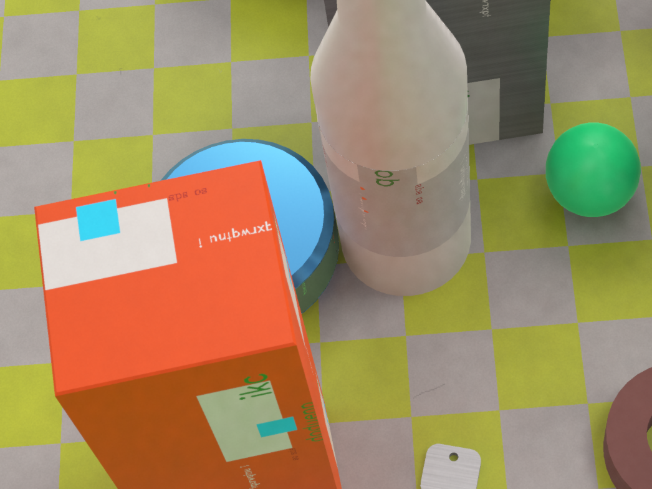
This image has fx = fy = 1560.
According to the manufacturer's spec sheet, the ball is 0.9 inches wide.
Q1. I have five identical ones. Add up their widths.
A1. 4.5 inches

